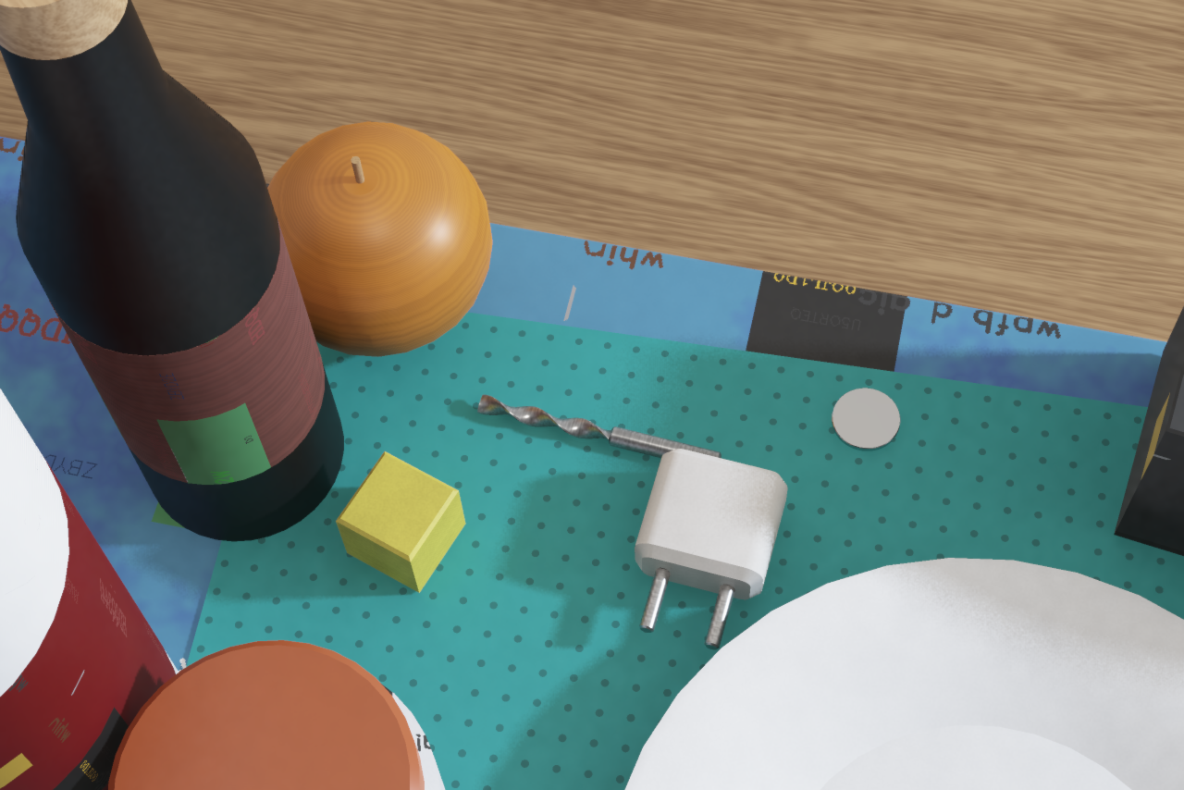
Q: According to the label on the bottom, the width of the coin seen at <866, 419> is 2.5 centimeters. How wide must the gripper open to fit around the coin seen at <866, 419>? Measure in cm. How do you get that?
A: Actual span ~ 2.5 cm (as stated)
Answer: 2.5 cm
